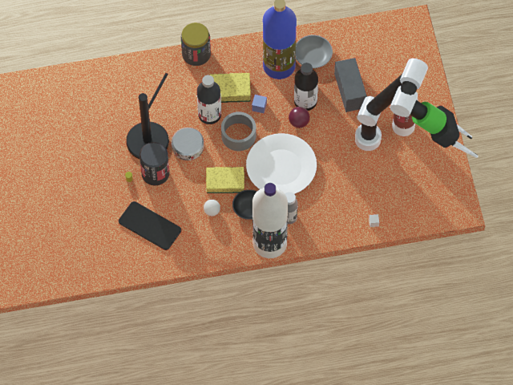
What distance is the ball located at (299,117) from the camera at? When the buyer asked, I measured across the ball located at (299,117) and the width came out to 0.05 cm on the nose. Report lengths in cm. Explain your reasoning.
0.05 cm can't be right, so I'll go by the picture.
Physical span ≈ 5.5 cm
Opposite edges: (288, 117), (309, 117)
Span in pixels = 309 - 288 = 21 px
Focal length ≈ 2100 px
Depth = focal length × physical span / span in pixels = 2100 × 5.5 / 21 = 550.0 cm
